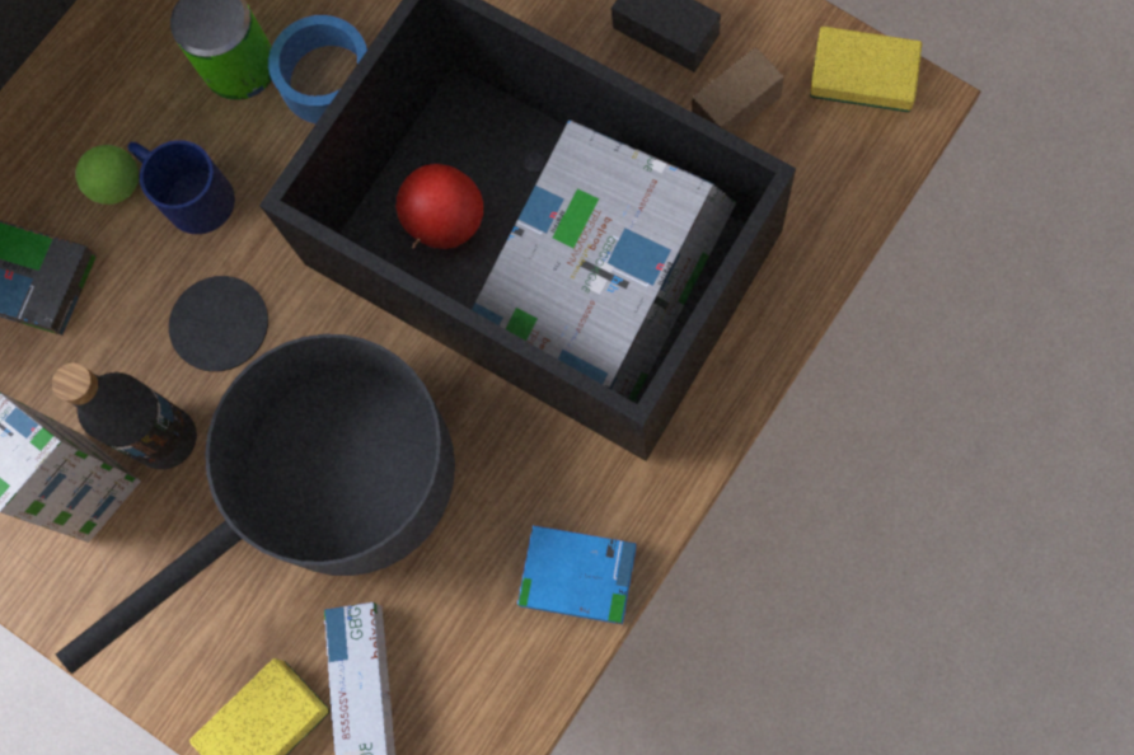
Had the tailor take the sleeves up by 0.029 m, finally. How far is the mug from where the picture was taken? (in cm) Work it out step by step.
True size ≈ 9.2 cm
Opposite edges: (155, 148), (218, 226)
Apparent size = sqrt((218 - 155)^2 + (226 - 148)^2) = 100 px
Focal length ≈ 1530 px
Distance = focal length * true size / apparent size = 1530 * 9.2 / 100 = 140.8 cm
